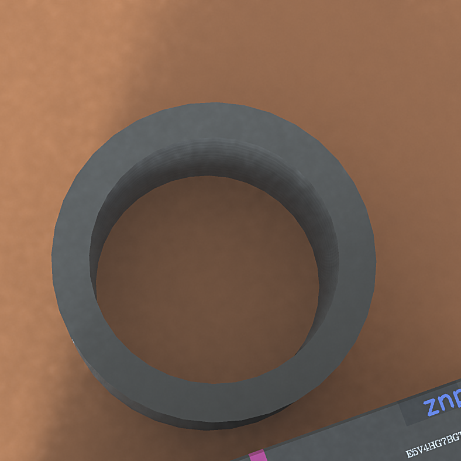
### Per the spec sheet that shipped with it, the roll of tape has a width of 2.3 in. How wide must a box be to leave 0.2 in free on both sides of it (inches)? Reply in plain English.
Going by the figure you gave, it's 2.7 in.

